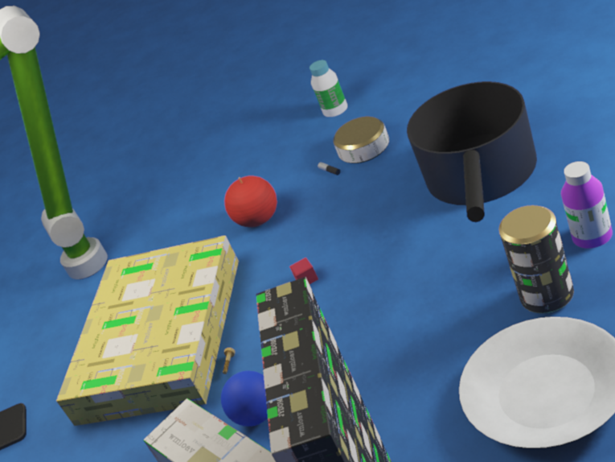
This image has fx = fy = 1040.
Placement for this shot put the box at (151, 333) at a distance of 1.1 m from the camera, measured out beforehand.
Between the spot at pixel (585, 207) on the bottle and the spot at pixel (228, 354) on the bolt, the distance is 0.391 m.
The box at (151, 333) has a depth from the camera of 1.1 m.
